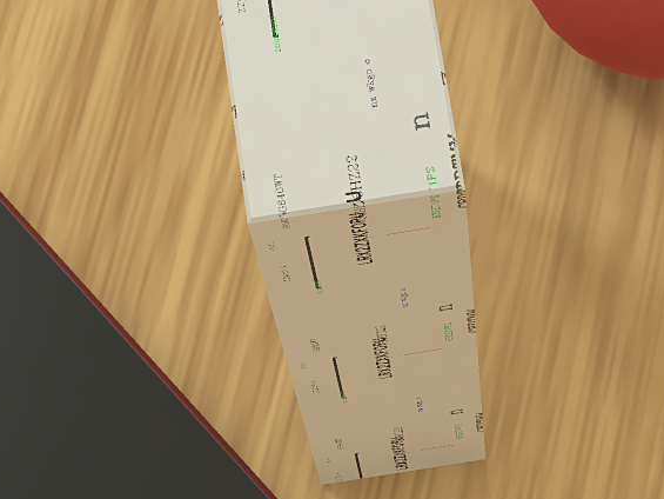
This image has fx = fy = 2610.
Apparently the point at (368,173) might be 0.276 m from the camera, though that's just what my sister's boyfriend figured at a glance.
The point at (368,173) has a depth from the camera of 0.495 m.
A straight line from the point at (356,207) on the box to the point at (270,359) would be 0.179 m long.
